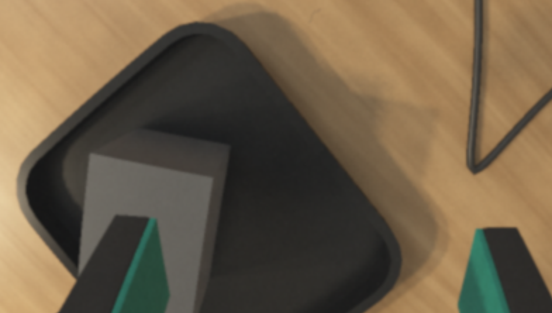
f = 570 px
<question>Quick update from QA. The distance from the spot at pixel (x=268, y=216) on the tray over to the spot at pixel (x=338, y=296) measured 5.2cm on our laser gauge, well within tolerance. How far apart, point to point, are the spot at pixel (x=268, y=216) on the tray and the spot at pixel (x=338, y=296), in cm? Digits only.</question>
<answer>5.2</answer>
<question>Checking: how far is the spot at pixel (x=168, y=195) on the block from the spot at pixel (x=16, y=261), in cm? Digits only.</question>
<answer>13.2</answer>
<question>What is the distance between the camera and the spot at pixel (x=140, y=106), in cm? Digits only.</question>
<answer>25</answer>
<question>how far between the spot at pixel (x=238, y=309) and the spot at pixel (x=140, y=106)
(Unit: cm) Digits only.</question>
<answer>10.6</answer>
